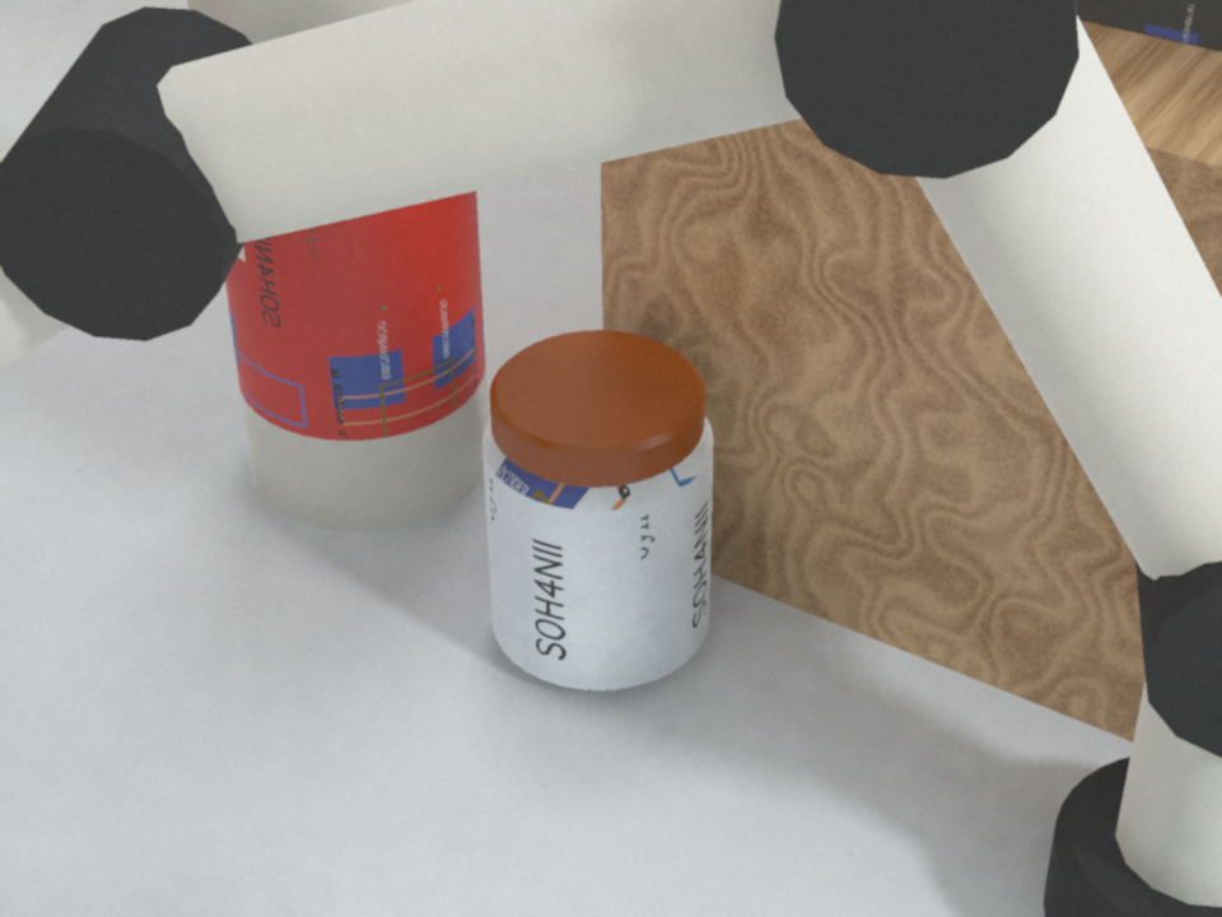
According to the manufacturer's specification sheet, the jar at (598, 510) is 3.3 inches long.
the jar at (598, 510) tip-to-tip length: 3.3 inches.
